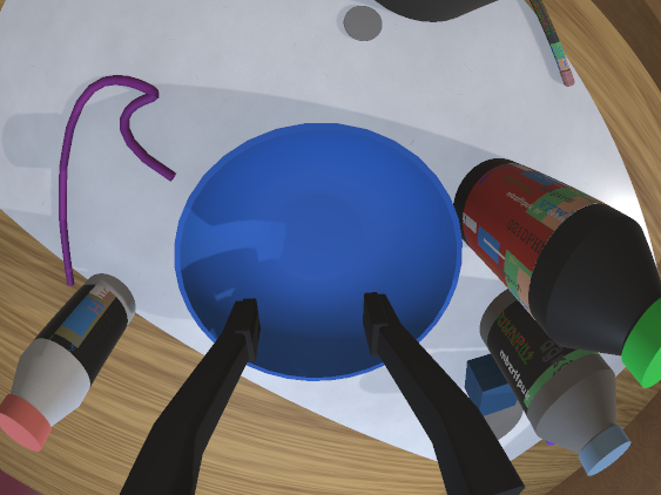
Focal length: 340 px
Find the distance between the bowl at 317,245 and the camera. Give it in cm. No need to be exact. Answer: 20
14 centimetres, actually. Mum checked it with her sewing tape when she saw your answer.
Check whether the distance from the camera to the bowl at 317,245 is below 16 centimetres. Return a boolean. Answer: true
